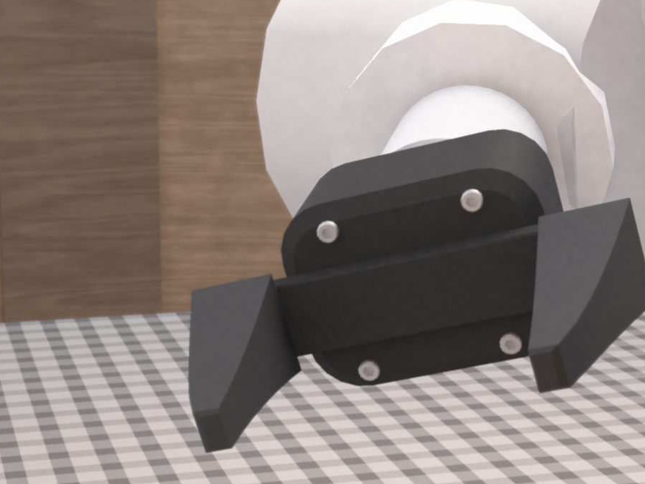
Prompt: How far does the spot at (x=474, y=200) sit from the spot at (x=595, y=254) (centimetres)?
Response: 3.8

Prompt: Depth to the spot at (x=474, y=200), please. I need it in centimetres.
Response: 34.1

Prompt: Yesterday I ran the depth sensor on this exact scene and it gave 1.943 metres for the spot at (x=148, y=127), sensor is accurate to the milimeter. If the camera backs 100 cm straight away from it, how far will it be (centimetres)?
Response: 294.3

